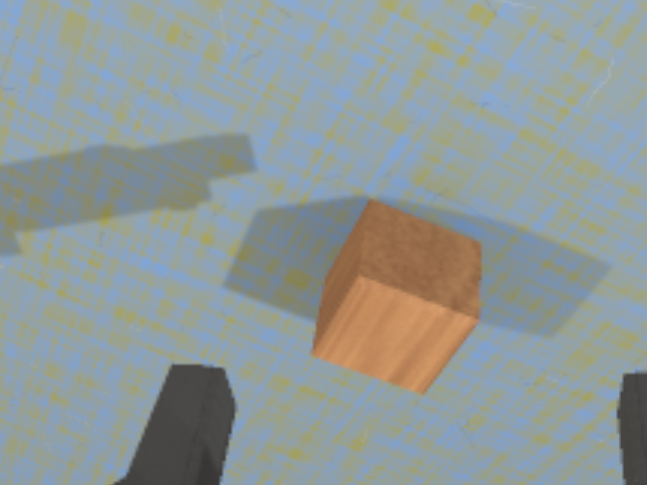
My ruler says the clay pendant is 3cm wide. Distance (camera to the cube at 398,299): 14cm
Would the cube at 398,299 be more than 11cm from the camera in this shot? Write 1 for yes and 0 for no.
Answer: 1
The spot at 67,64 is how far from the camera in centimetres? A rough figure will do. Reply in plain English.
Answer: That's 15cm.
